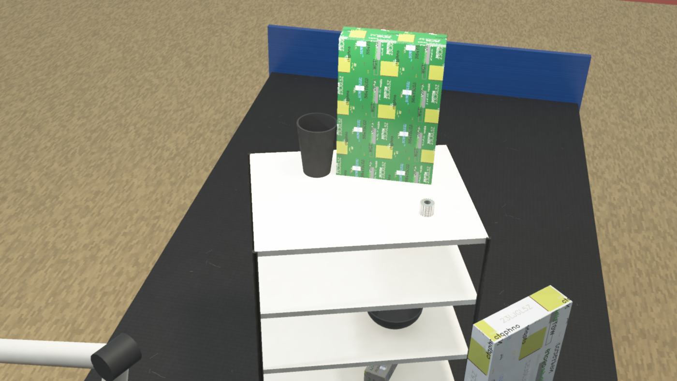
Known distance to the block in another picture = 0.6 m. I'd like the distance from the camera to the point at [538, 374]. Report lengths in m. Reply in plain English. 1.48 m from the camera.
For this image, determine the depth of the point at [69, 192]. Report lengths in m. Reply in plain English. 3.35 m from the camera.
